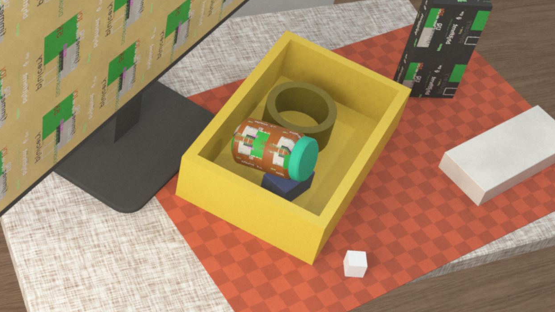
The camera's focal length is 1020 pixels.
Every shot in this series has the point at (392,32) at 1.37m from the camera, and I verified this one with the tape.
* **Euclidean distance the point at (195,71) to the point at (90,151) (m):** 0.19
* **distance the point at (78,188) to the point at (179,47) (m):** 0.19
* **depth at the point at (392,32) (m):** 1.37
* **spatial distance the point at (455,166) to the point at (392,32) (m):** 0.26
